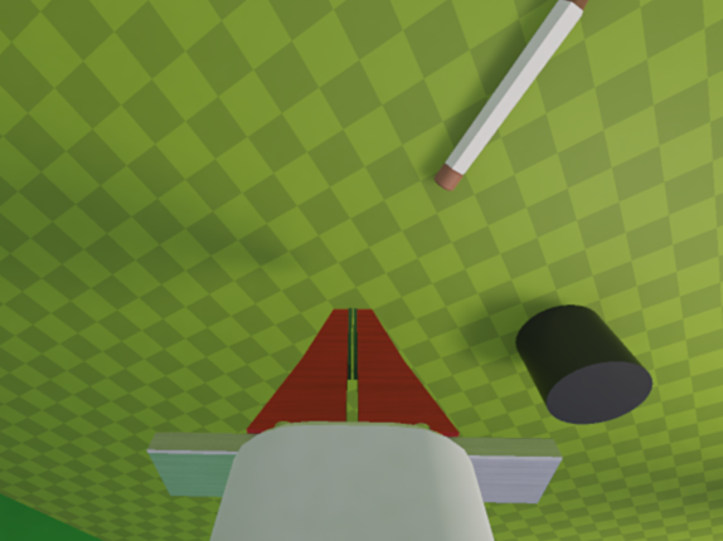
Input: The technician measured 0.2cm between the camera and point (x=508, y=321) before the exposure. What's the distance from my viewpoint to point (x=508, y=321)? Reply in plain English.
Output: Roughly 20.9cm. The 0.2cm figure must have the wrong number or unit.
